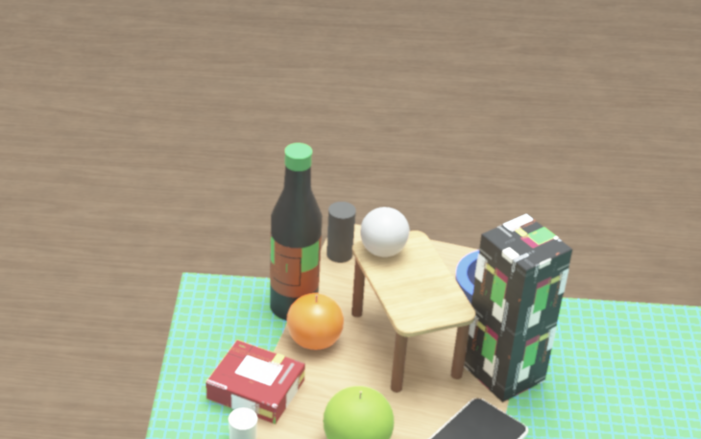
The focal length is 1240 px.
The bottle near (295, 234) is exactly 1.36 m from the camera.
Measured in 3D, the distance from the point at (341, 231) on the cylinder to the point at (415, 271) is 0.16 m.
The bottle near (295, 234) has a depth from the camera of 1.36 m.
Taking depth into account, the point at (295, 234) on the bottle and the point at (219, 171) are 1.84 m apart.
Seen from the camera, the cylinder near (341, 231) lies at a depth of 1.5 m.
